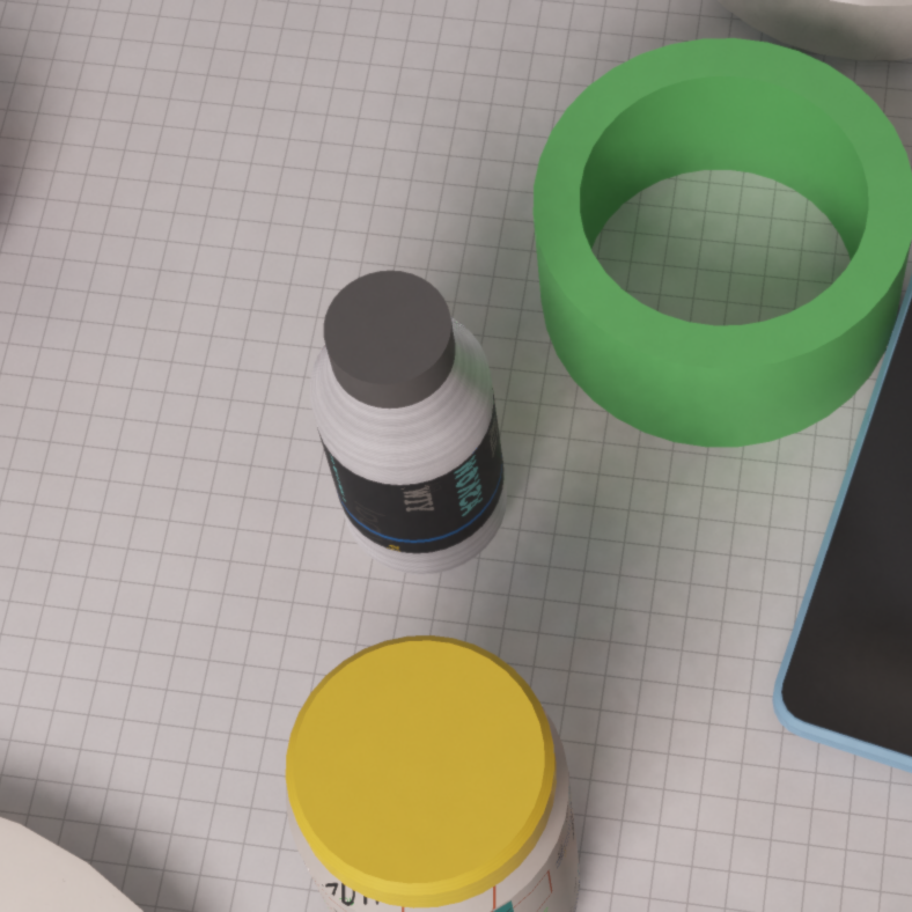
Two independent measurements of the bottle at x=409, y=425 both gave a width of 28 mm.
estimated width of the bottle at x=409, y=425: 28 mm.
